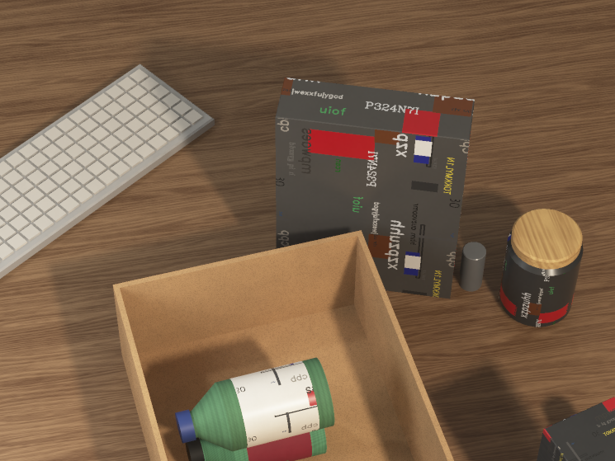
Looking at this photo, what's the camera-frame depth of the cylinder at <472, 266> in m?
1.81 meters
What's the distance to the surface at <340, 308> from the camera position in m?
1.82 meters
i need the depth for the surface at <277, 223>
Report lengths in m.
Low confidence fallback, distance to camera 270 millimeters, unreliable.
1.78 meters
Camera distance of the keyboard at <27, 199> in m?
1.9 meters
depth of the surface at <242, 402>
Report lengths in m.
1.59 meters
